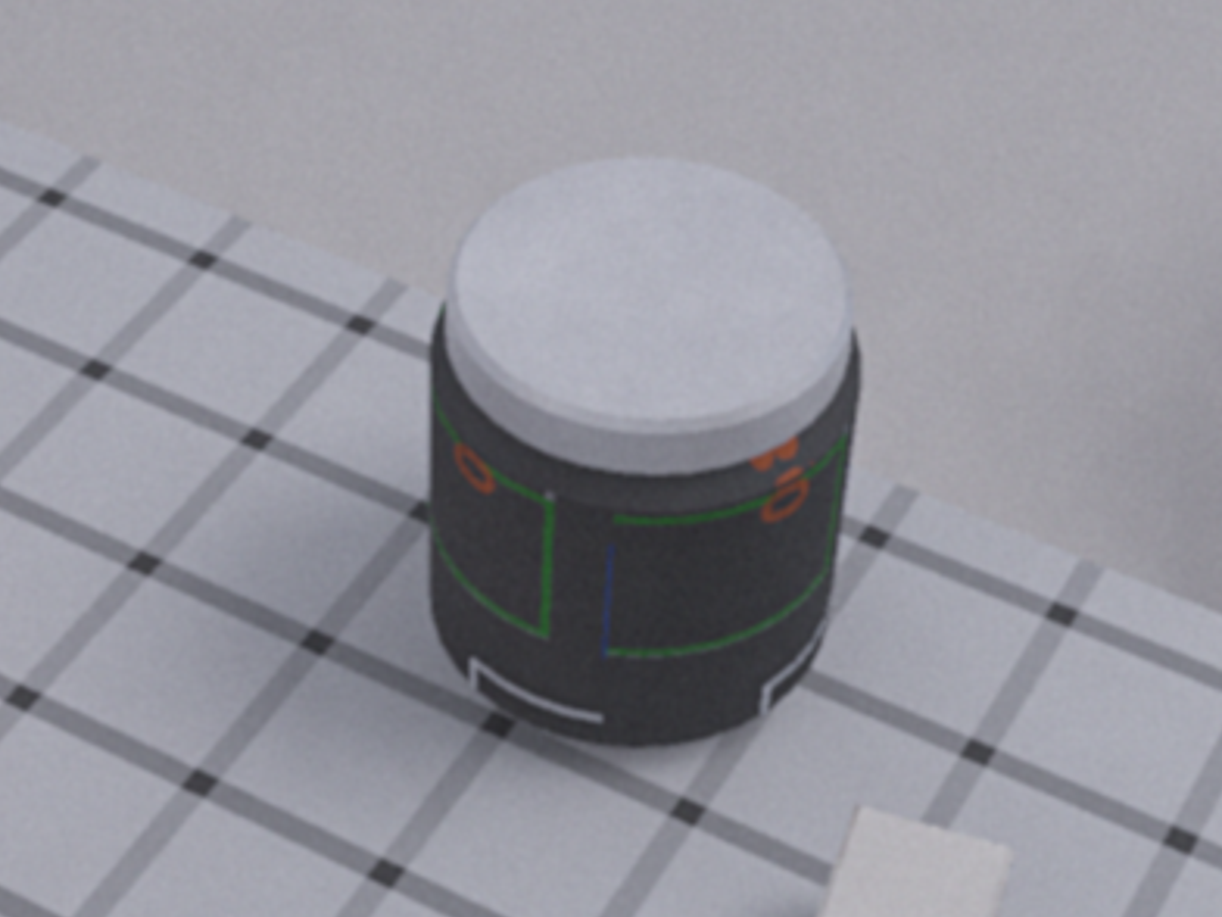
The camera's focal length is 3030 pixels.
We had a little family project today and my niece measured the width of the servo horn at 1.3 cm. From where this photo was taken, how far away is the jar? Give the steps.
Physical size ≈ 8.6 cm
Opposite edges: (428, 452), (852, 452)
Size in the image = 852 - 428 = 424 px
Distance from the camera = focal length · physical size / size in the image = 3030 · 8.6 / 424 = 61.5 cm
